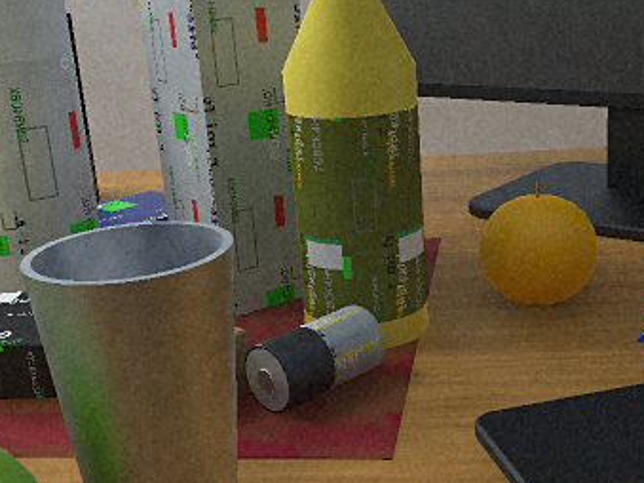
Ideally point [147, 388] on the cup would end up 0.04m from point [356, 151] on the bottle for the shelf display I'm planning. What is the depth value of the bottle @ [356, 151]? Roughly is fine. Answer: 0.47m
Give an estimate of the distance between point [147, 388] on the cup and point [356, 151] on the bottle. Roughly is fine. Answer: 0.21m
